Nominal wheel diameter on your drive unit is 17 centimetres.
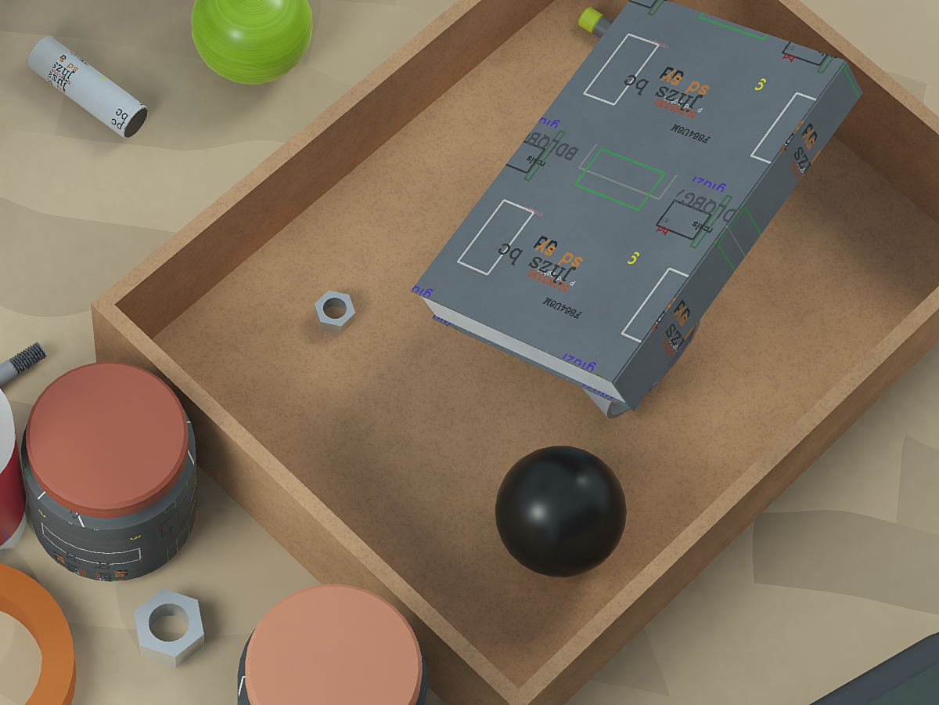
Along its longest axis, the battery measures 7 centimetres.
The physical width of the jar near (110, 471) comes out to 8 centimetres.
